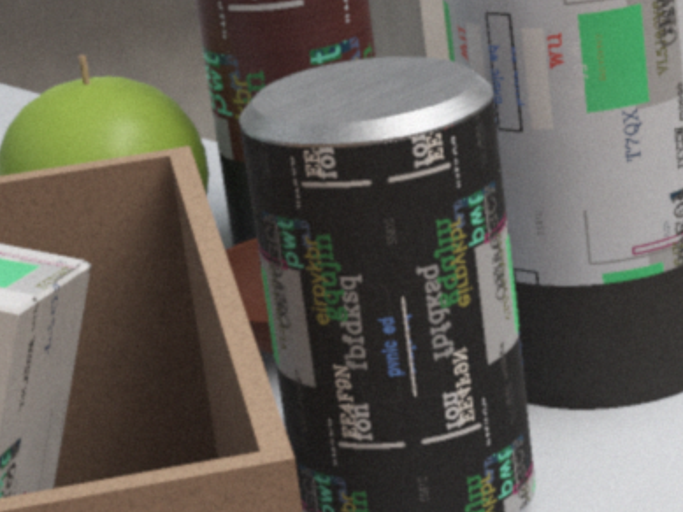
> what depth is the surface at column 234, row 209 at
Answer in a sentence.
The depth is 902 mm.
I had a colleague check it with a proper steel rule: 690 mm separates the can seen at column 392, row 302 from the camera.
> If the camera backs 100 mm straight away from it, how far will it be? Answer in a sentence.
Going by the figure you gave, it's 790 mm.
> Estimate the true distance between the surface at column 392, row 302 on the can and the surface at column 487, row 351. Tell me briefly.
34 mm
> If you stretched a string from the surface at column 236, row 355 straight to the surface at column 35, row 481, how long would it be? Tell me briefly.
64 mm
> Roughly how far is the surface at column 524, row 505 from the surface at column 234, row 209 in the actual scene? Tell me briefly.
Straight line: 273 mm.
